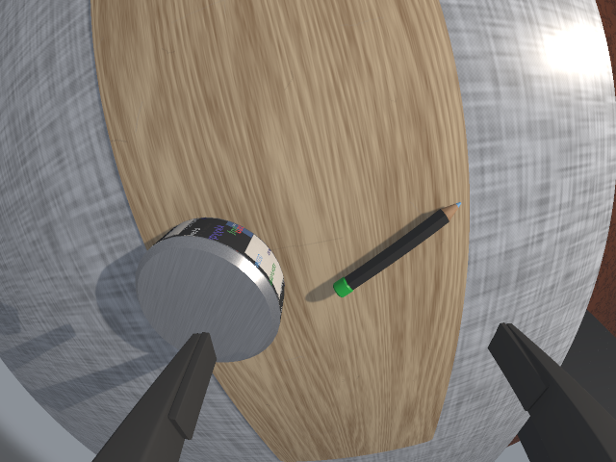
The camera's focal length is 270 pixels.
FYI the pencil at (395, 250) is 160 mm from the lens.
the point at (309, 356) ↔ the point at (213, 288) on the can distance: 113 mm
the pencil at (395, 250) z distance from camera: 160 mm
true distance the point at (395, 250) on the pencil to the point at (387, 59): 113 mm
